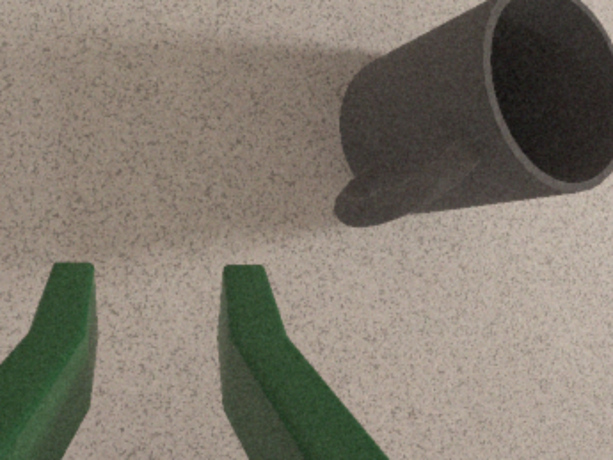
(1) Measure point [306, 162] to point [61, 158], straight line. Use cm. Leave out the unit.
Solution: 9.7
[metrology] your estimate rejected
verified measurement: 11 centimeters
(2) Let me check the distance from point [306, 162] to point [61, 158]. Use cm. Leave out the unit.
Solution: 11
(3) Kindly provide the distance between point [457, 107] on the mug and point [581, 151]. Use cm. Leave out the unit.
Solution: 7
